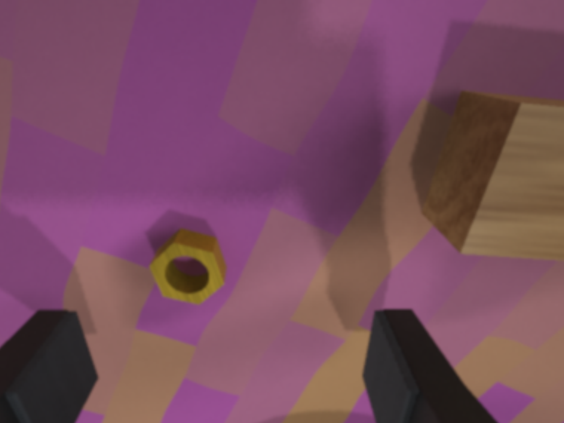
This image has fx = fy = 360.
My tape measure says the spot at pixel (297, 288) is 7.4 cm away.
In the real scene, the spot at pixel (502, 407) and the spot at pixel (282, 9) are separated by 10.7 cm, point to point.
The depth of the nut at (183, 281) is 6.9 cm.
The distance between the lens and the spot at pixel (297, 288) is 7.4 cm.
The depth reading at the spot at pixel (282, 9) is 5.6 cm.
